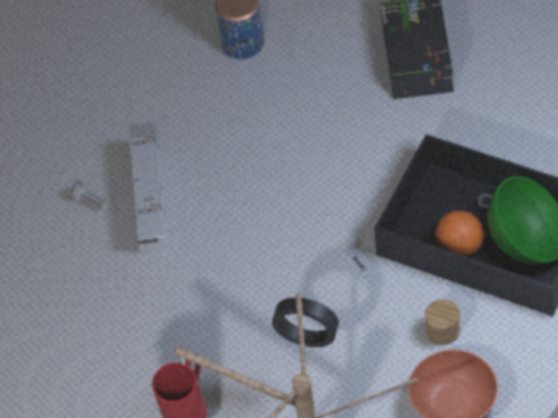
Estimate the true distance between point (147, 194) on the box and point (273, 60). Approximately 1.2ft.
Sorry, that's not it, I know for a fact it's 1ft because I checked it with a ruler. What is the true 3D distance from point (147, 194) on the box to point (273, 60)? The answer is 1ft.
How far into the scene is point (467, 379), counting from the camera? 10.9ft from the camera.
